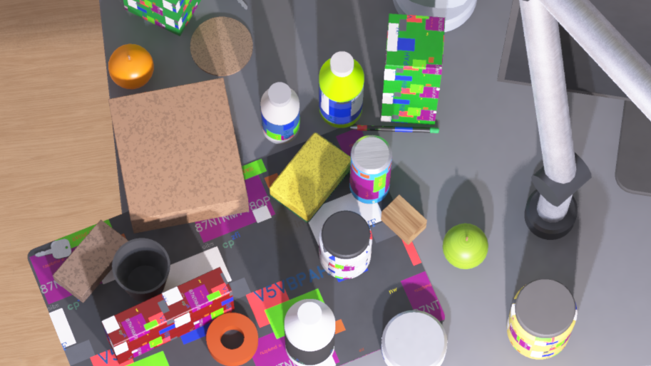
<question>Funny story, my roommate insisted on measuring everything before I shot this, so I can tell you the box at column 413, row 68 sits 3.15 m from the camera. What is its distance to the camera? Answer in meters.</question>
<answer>3.15 m</answer>
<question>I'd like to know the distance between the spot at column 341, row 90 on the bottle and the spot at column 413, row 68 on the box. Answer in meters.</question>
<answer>0.12 m</answer>
